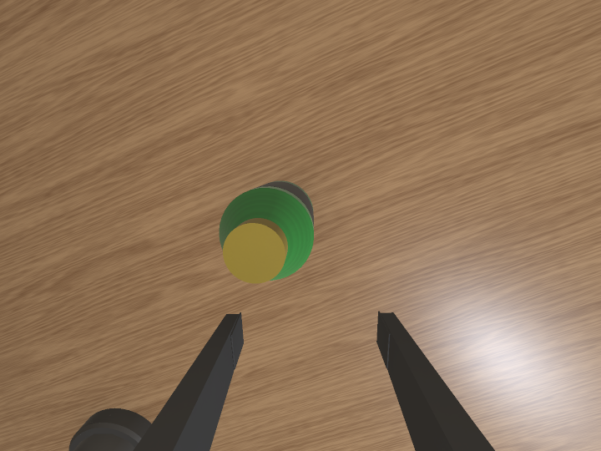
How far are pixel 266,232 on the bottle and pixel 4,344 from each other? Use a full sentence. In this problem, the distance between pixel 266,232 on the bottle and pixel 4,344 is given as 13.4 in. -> The segment joining pixel 266,232 on the bottle and pixel 4,344 has a length of 13.4 in.
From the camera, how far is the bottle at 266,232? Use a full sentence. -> Relative to the camera, the bottle at 266,232 sits at a depth of 5 in.
